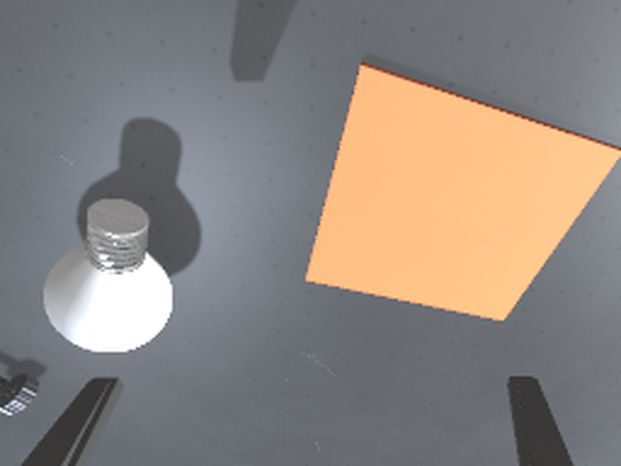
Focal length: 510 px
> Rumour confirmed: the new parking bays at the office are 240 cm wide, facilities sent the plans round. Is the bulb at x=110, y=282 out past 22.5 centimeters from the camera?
No
